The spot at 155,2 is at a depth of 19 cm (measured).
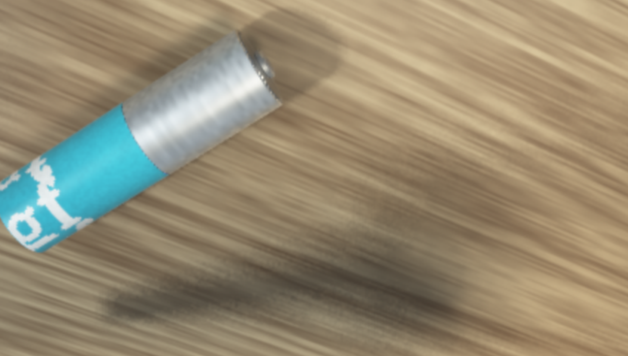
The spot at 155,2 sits 19 cm from the camera.
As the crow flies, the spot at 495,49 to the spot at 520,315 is 8 cm.
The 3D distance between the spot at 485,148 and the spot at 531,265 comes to 4 cm.
